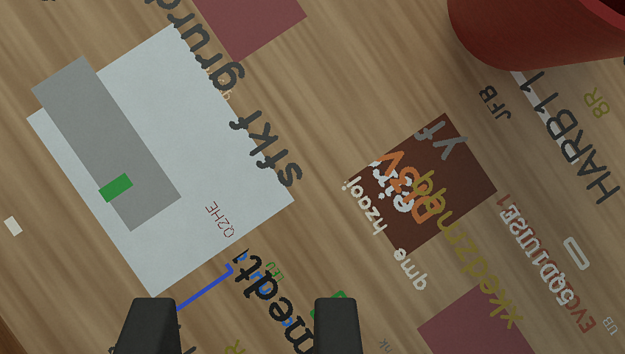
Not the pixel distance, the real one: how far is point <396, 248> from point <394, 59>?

6.9 centimetres.

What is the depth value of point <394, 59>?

20.3 centimetres.

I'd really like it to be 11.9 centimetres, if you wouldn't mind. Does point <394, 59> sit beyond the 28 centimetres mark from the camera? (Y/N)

N.

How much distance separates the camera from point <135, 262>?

19.6 centimetres.

